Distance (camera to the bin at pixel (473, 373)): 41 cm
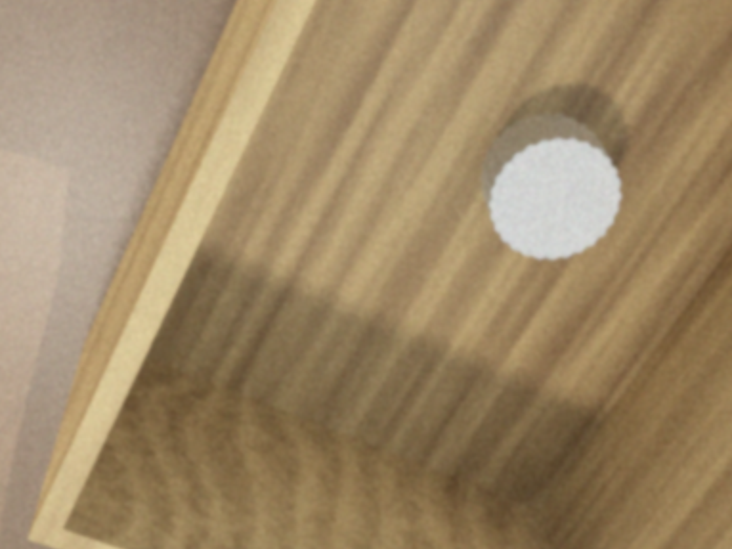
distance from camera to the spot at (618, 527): 38.5 cm
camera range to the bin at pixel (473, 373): 41 cm
